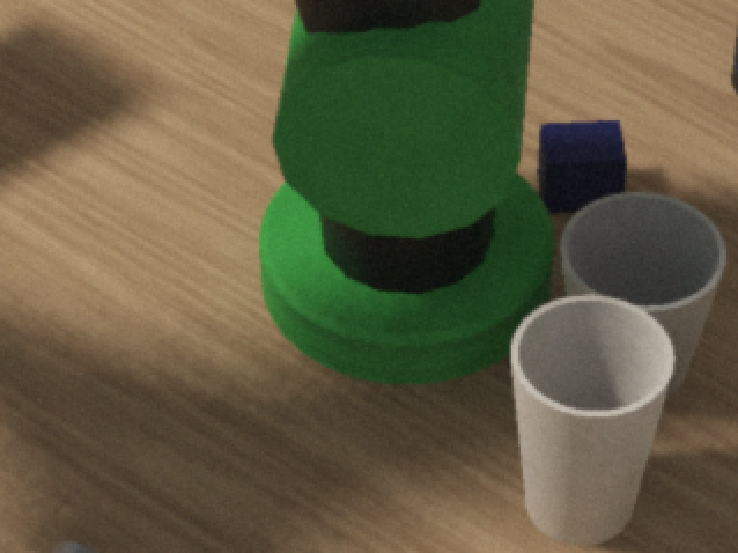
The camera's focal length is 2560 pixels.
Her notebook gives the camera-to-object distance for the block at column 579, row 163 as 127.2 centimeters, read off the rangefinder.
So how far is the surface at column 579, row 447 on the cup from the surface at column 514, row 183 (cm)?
20.9 centimeters.

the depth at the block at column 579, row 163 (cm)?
127.2 centimeters.

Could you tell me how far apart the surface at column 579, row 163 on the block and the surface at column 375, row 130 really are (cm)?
18.9 centimeters.

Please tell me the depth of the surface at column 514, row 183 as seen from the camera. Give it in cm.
126.2 centimeters.

